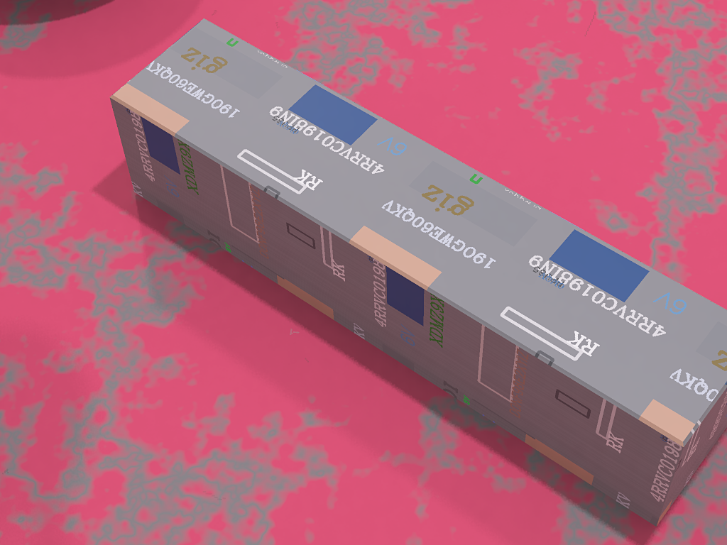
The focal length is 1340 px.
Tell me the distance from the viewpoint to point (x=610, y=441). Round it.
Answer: Close to 14 inches.
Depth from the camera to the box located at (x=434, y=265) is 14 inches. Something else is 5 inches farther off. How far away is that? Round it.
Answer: That comes to 19 inches.
